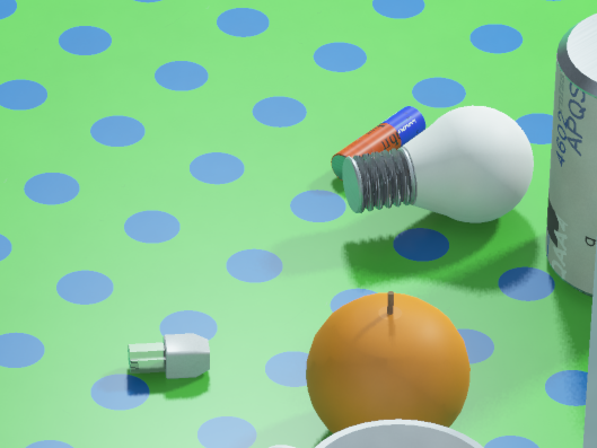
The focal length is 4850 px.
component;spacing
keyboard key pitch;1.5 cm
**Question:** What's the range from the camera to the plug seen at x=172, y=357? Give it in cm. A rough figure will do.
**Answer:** about 202 cm

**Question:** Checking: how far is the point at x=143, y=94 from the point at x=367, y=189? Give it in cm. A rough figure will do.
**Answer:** about 15 cm

